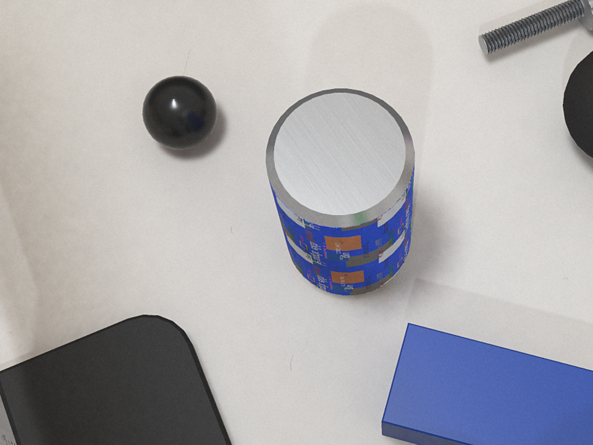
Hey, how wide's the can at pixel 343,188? 6.2 centimeters
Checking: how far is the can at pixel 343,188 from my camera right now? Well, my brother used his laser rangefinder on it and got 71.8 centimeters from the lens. 71.8 centimeters
